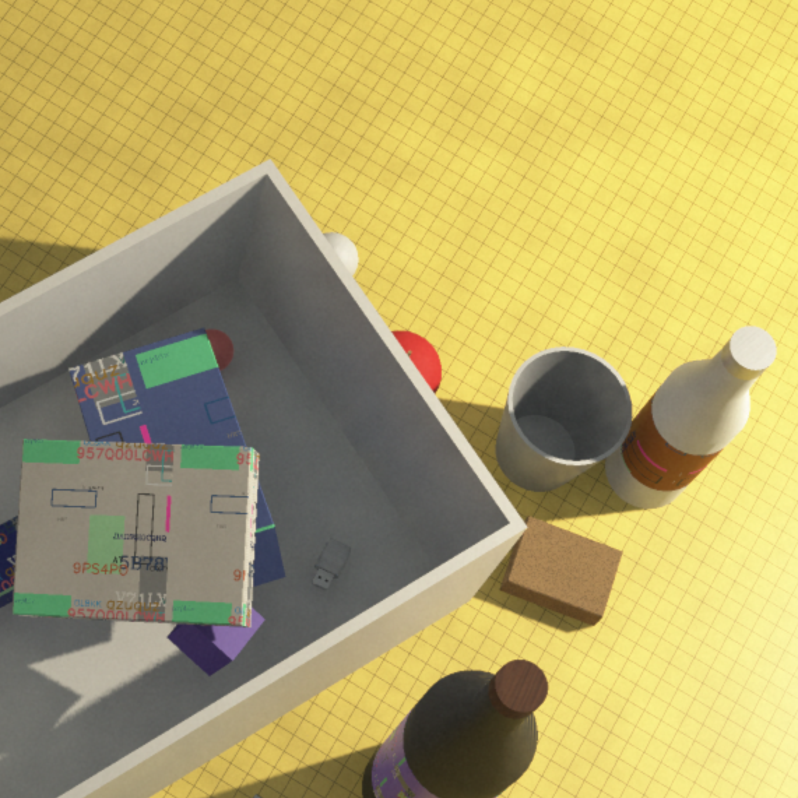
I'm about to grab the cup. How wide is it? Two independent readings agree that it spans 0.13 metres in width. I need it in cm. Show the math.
Physical size: about 13.0 cm (your figure)
There's nothing to calculate: the width is 13.0 cm.
